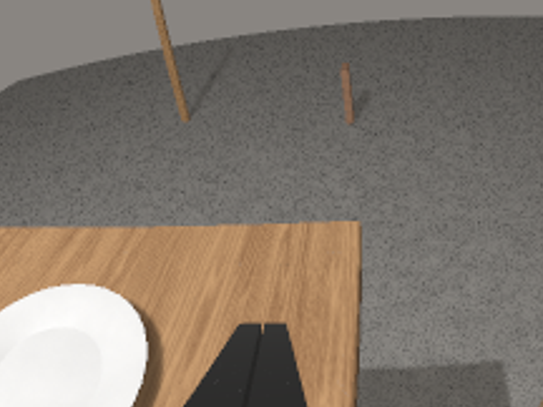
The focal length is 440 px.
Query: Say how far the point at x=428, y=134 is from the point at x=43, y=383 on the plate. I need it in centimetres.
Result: Approx. 203.1 centimeters.
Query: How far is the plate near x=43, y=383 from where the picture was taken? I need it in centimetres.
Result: Approx. 28.7 centimeters.
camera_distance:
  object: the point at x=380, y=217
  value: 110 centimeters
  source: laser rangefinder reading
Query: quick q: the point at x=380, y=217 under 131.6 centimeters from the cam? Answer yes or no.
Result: Yes.
